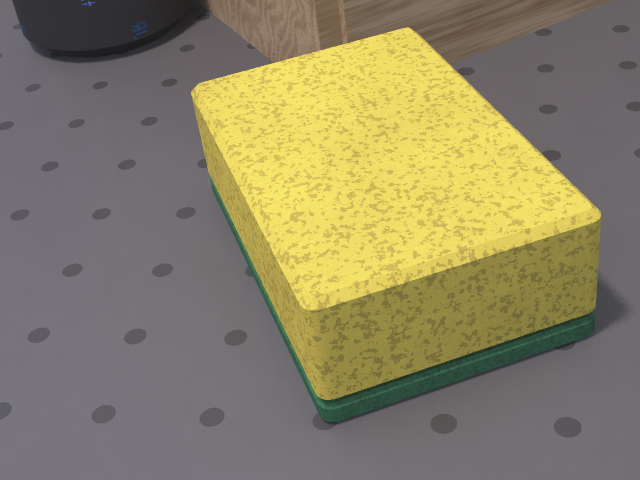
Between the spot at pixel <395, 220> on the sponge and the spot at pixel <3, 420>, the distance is 102 millimetres.
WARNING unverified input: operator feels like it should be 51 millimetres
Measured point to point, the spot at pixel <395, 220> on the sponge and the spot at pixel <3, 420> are 102 millimetres apart.
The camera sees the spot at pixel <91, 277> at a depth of 274 millimetres.
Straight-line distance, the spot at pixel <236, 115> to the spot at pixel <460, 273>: 83 millimetres.
